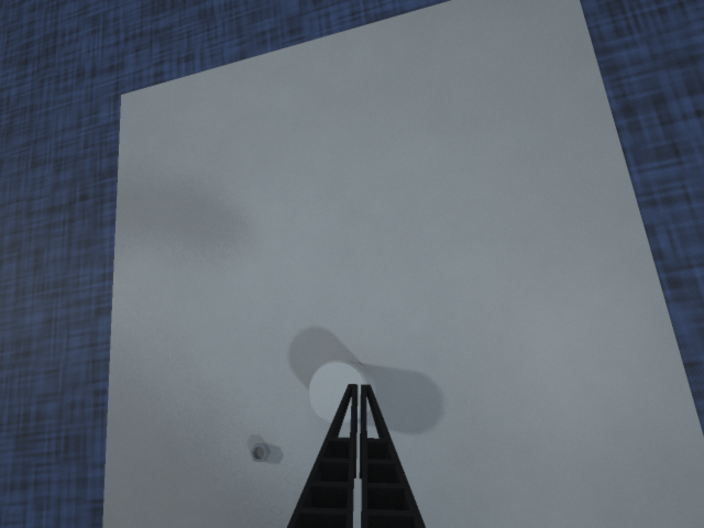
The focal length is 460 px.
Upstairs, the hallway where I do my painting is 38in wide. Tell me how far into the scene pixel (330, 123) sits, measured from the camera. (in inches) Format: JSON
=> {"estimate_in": 12.5}
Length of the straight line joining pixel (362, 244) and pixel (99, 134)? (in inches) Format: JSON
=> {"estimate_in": 9.6}
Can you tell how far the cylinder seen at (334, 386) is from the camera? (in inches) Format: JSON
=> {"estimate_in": 9.9}
